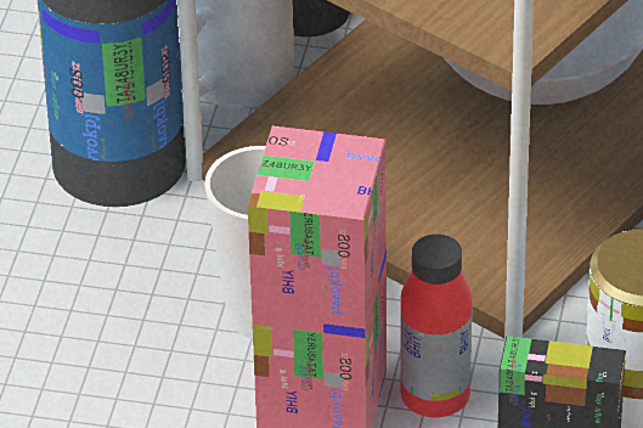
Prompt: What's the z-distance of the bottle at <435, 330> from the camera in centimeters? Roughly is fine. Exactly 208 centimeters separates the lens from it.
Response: From what you told me, 208 centimeters.

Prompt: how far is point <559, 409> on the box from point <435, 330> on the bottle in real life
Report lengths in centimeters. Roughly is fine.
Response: It comes to 9 centimeters.

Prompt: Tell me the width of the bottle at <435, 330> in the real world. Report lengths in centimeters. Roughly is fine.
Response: 4 centimeters

